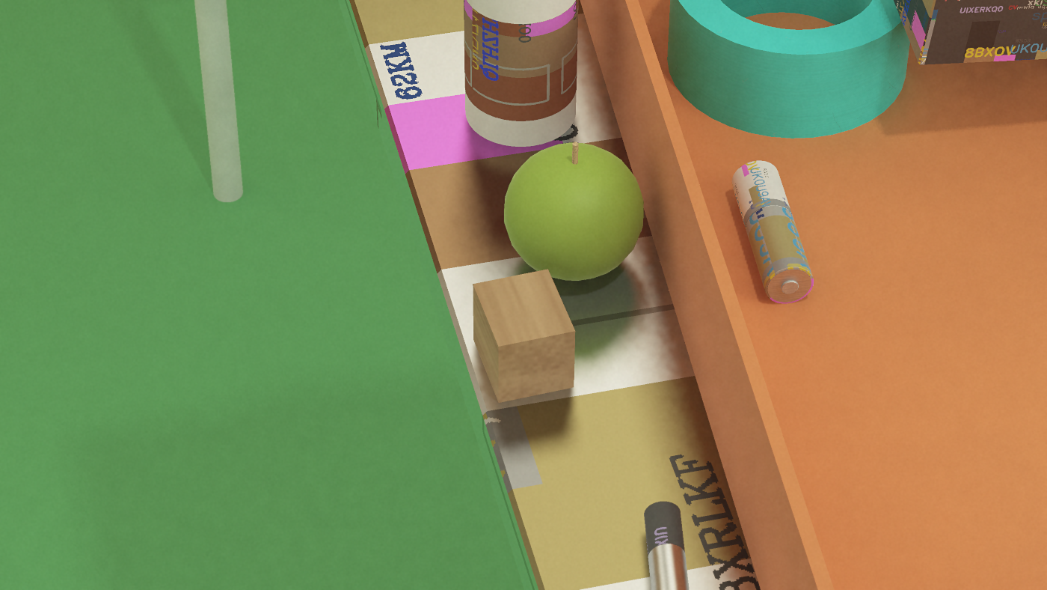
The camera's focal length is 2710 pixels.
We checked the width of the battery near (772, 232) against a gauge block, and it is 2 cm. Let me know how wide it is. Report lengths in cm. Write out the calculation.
True size = 2.0 cm (your figure)
Answer: 2.0 cm
